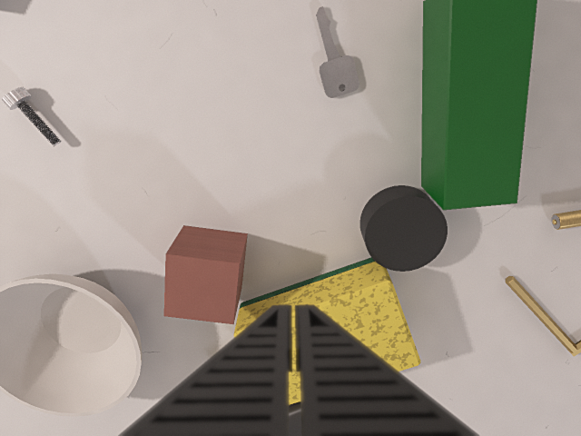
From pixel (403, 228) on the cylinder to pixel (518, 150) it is 8 centimetres.
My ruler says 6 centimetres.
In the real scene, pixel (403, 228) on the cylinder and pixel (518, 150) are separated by 6 centimetres, point to point.
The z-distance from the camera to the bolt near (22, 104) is 19 centimetres.
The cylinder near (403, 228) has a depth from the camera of 21 centimetres.
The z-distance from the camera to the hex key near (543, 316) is 24 centimetres.
